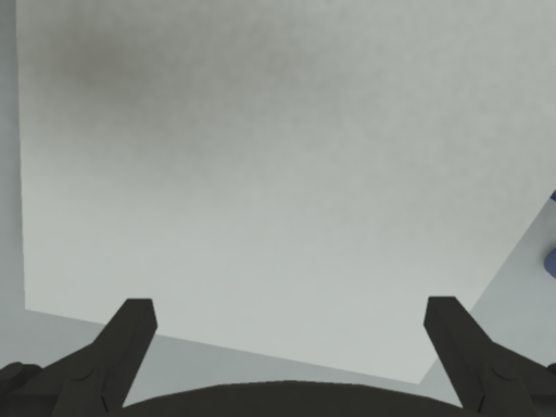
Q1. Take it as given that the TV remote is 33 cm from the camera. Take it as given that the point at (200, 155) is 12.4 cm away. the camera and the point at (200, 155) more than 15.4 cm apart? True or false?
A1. false

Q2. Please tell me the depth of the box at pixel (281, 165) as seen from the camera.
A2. The camera is 12.6 cm from the box at pixel (281, 165).

